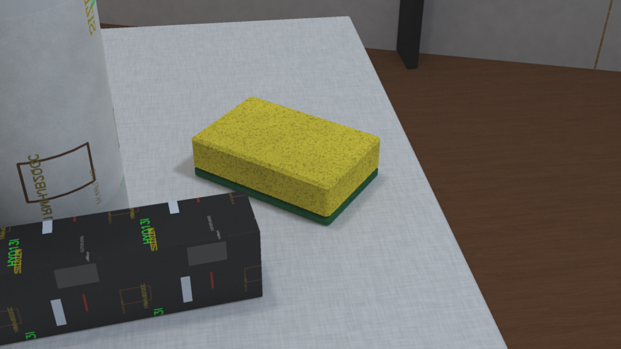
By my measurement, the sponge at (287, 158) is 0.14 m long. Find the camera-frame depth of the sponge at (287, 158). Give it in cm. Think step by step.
Actual size = 14.0 cm, as given
Opposite edges: (201, 131), (366, 186)
Apparent size = sqrt((366 - 201)**2 + (186 - 131)**2) = 174 px
Focal length ~ 750 px
Distance = focal length * actual size / apparent size = 750 * 14.0 / 174 = 60.3 cm
